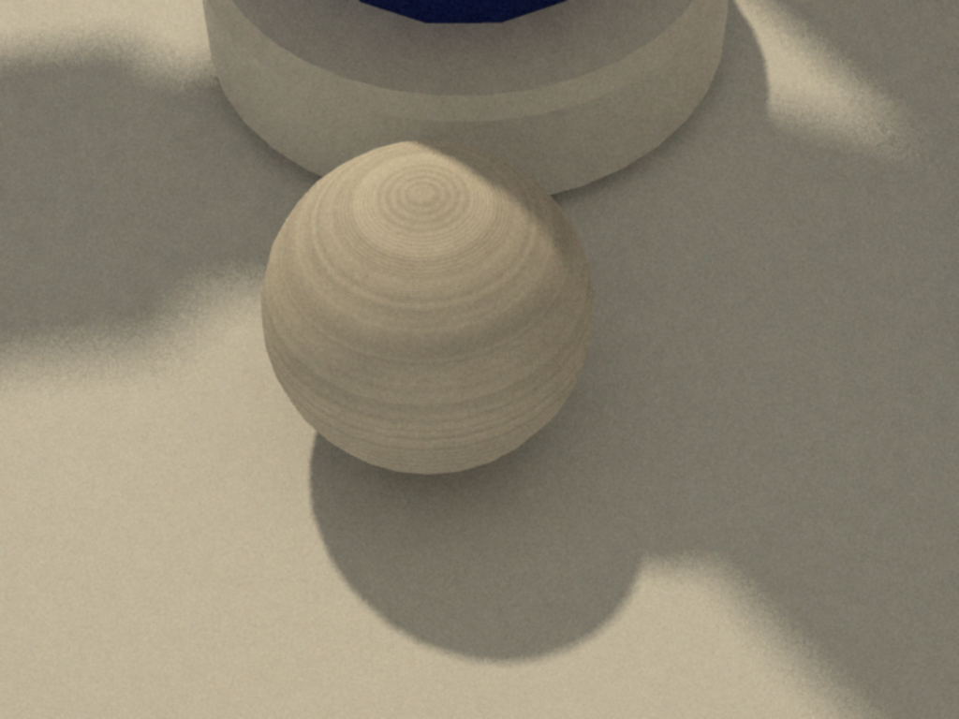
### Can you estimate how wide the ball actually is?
2.5 in.

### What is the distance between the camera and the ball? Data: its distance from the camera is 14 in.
14 in.

